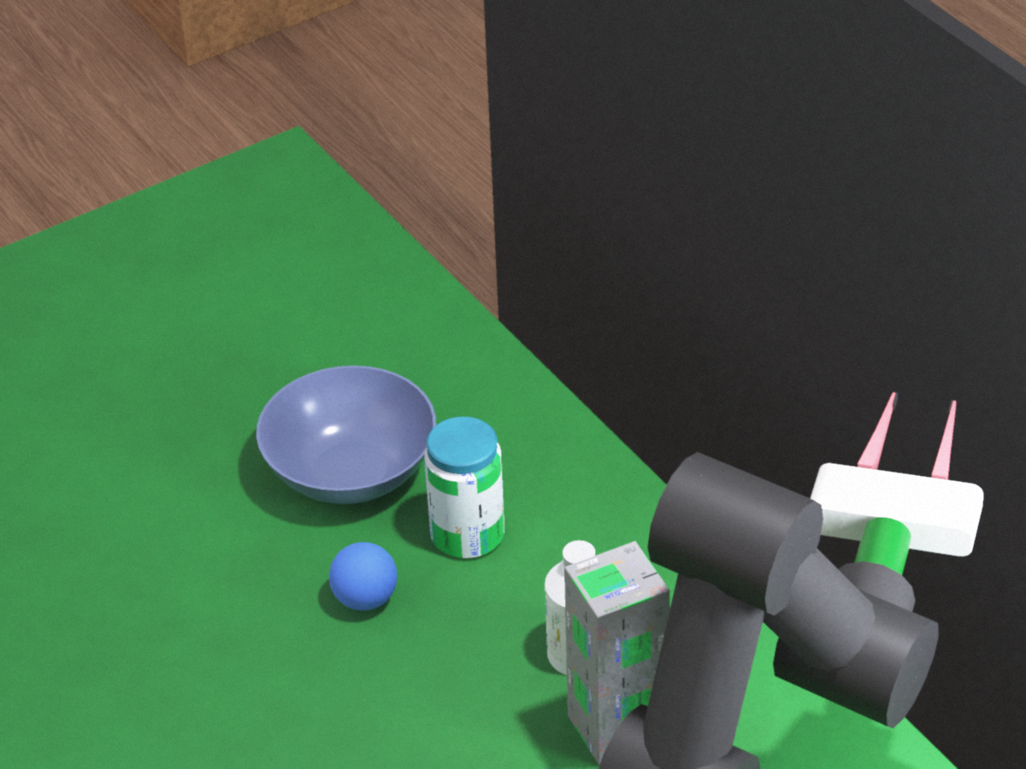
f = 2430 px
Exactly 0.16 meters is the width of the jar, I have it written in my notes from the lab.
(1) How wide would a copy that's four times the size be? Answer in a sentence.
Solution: That would be 0.64 meters.
